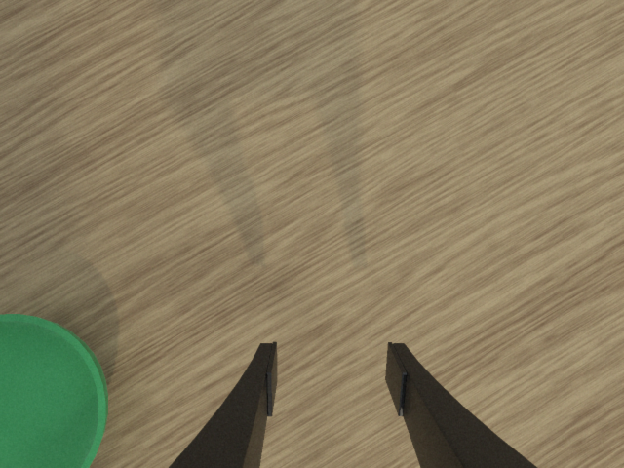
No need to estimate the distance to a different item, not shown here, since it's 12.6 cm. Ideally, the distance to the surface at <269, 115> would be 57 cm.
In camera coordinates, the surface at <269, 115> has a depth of 15.2 cm.
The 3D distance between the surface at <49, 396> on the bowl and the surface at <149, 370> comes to 4.6 cm.
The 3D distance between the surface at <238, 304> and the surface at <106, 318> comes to 6.6 cm.
